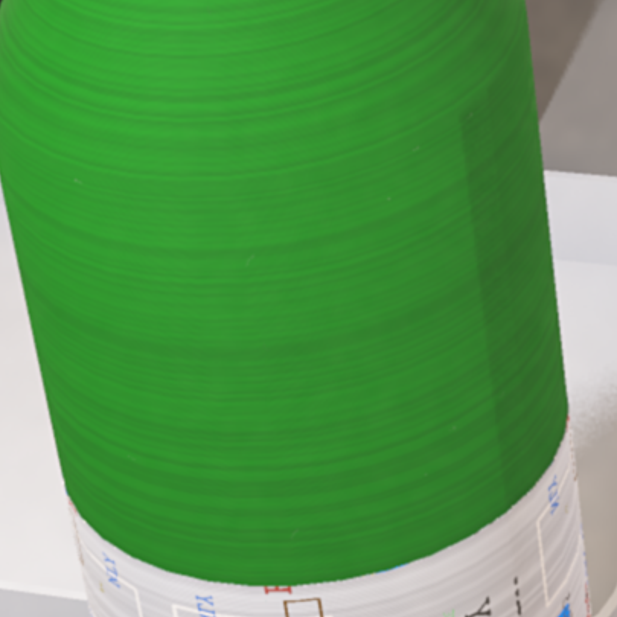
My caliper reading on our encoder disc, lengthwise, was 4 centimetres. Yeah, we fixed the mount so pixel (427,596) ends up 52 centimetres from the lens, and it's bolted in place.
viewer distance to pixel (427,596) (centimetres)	52
